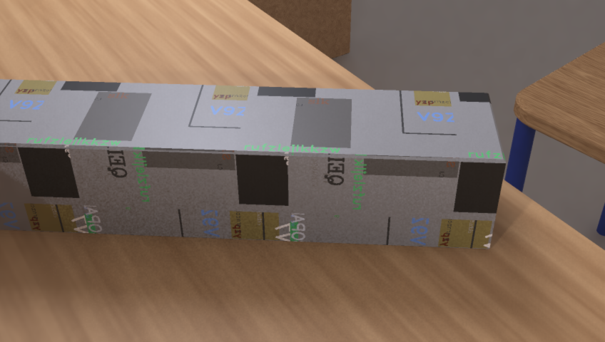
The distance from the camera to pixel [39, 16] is 15.3 inches.
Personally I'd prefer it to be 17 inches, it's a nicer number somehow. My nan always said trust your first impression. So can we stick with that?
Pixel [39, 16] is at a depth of 15.3 inches.
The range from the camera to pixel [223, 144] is 9.1 inches.
